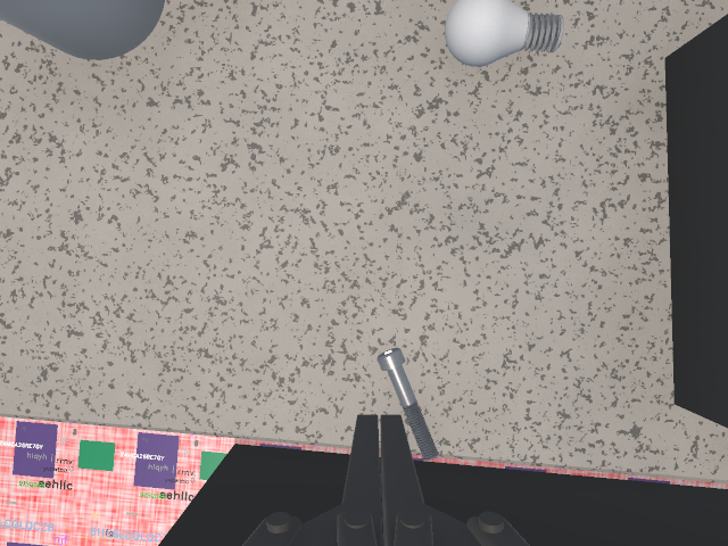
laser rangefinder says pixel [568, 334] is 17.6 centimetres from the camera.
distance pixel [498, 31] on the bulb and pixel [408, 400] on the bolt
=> The distance from pixel [498, 31] on the bulb to pixel [408, 400] on the bolt is 12.8 centimetres.
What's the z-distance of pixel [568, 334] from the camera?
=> Pixel [568, 334] sits 17.6 centimetres from the camera.
